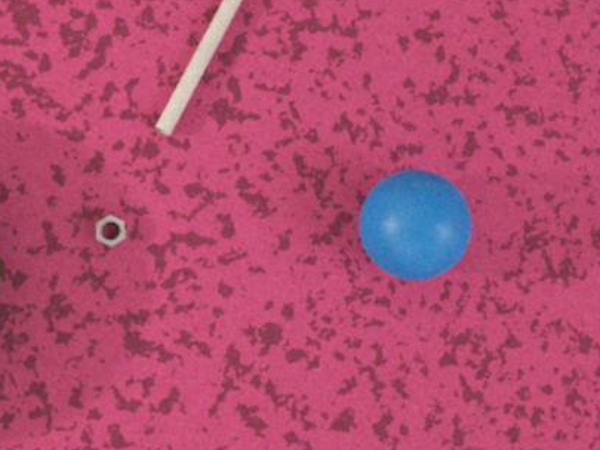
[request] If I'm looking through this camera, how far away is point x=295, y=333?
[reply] 10.9 inches
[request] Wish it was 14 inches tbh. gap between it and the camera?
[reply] 10.9 inches
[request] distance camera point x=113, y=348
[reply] 10.3 inches
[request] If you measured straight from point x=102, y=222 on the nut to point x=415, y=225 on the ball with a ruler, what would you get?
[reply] 4.2 inches
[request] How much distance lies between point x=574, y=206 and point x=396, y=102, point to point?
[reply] 3.4 inches
